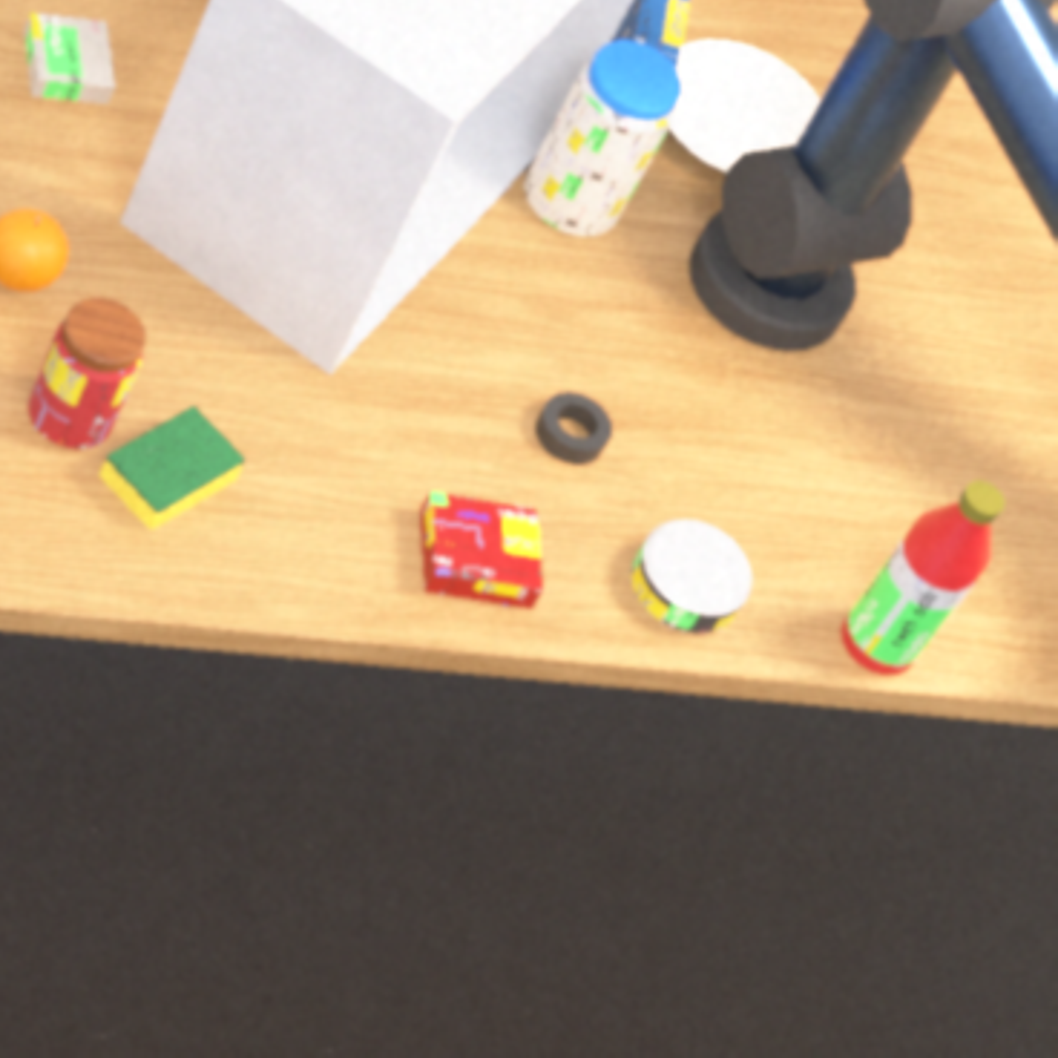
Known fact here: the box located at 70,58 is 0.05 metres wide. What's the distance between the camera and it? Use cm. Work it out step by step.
Actual size = 5.0 cm, as given
Edges: (30, 58), (110, 58)
Apparent size = 110 - 30 = 80 px
Focal length ≈ 3790 px
Distance = focal length × actual size / apparent size = 3790 × 5.0 / 80 = 236.9 cm
